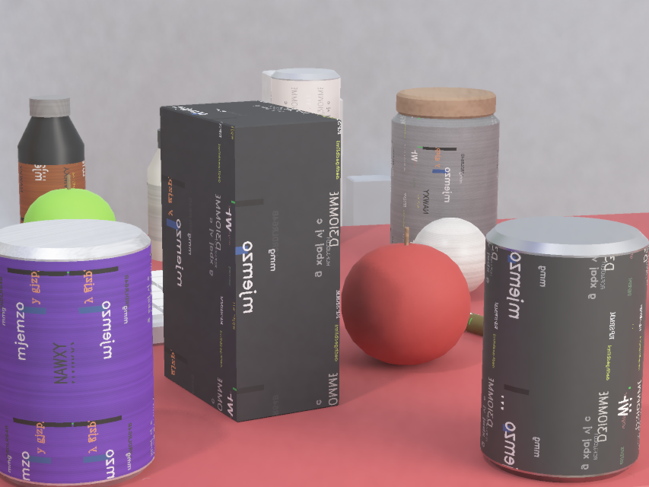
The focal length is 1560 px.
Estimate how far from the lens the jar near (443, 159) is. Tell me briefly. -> Estimated at 108.6 centimetres.
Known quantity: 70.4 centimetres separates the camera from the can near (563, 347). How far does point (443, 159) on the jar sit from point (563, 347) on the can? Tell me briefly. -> 42.3 centimetres
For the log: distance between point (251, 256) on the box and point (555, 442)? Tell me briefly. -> 18.3 centimetres
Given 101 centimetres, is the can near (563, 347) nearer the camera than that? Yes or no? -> yes
